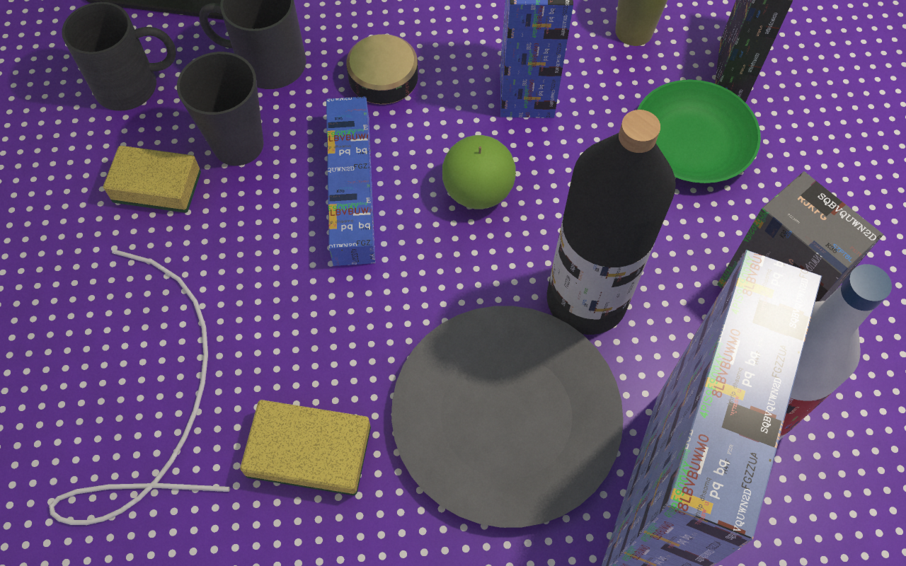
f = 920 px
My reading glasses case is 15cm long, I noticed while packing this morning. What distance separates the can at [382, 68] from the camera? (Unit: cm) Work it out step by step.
Actual size ≈ 8.3 cm
Edge pixels: (347, 68), (417, 68)
Apparent size = 417 − 347 = 70 px
Depth = focal length × actual size / apparent size = 920 × 8.3 / 70 = 109.1 cm
